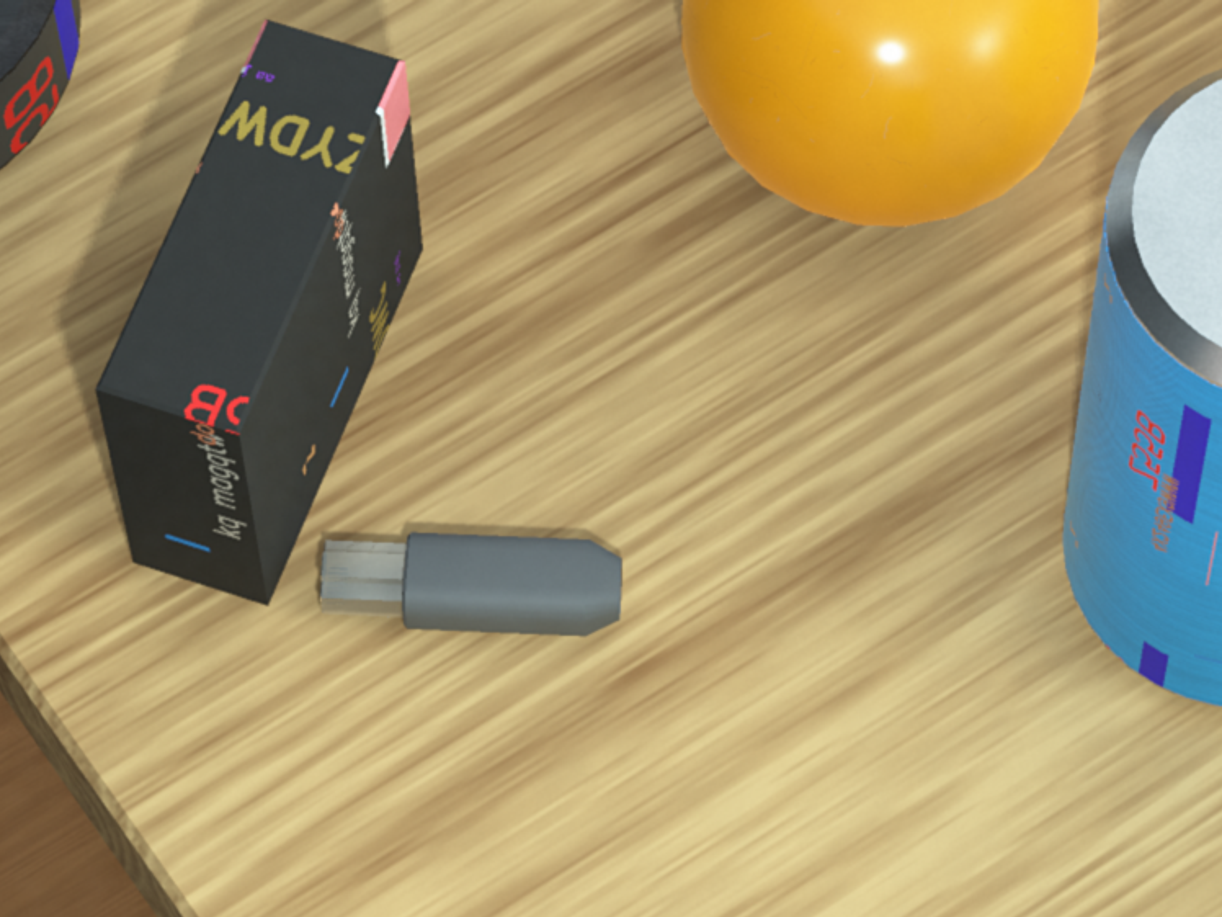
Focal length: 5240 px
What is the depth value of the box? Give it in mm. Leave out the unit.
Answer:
902
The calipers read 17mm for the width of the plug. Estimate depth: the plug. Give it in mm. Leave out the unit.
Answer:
931
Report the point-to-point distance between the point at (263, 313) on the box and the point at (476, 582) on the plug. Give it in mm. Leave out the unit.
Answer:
69
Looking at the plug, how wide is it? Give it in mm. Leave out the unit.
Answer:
17
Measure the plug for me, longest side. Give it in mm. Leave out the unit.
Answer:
54
